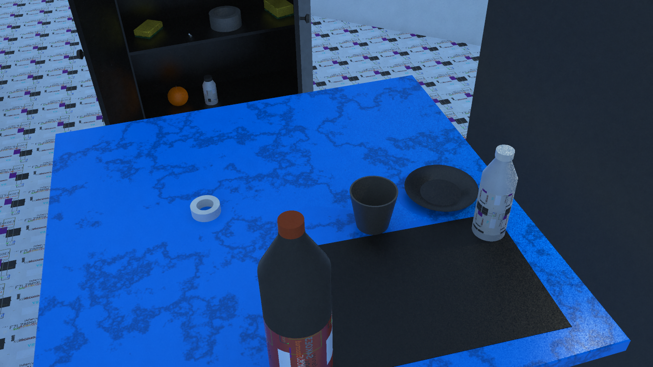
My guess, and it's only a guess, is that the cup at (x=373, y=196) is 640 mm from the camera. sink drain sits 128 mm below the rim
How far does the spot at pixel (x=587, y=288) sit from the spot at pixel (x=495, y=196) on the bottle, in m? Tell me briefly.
About 0.209 m, straight-line.
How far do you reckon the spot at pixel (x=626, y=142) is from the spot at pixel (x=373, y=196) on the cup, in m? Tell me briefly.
It comes to 0.476 m.
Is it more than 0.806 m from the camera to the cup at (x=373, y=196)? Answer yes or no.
Yes
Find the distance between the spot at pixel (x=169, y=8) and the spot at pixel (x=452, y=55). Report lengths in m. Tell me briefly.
Looks like 1.591 m.
